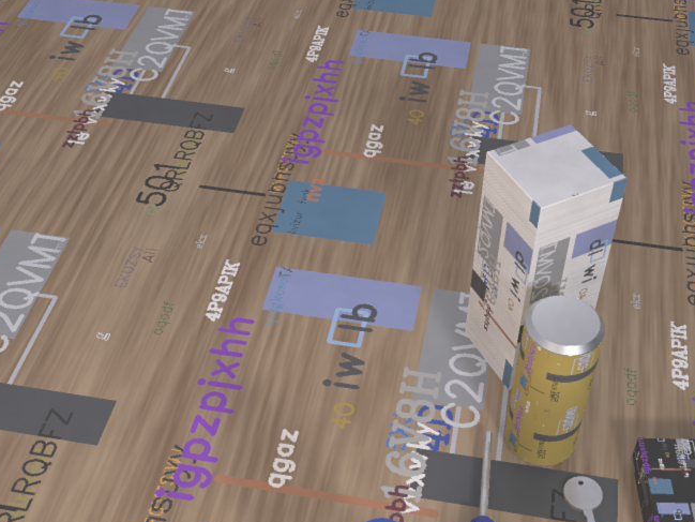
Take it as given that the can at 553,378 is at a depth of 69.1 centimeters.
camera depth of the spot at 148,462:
76.9 centimeters
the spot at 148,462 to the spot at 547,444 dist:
29.1 centimeters
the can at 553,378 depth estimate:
69.1 centimeters
